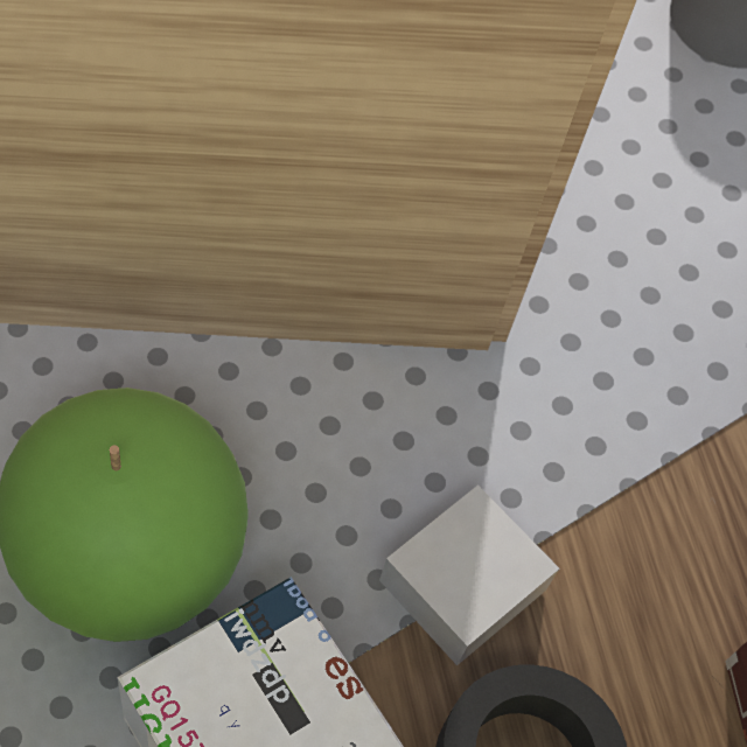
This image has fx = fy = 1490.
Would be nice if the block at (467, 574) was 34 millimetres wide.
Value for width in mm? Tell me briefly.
roughly 39 mm
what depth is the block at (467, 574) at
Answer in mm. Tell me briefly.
Roughly 417 mm from the viewpoint.
